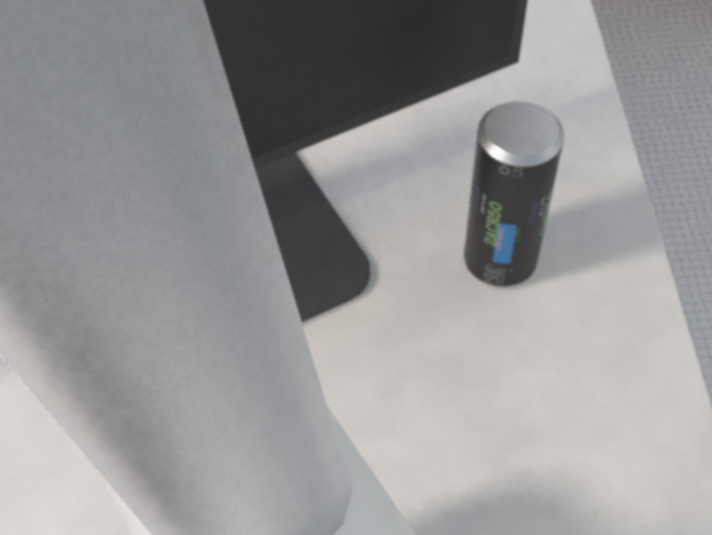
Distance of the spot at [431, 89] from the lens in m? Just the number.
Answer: 0.754
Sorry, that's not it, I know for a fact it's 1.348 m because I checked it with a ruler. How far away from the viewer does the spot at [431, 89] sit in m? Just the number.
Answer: 1.348
